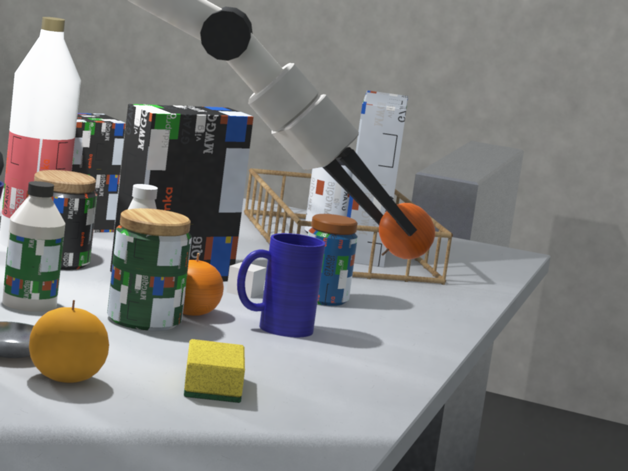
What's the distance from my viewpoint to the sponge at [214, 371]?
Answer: 175 cm
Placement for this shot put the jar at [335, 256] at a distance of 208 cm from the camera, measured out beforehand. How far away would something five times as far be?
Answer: 1040 cm
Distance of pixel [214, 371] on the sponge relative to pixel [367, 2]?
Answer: 252 cm
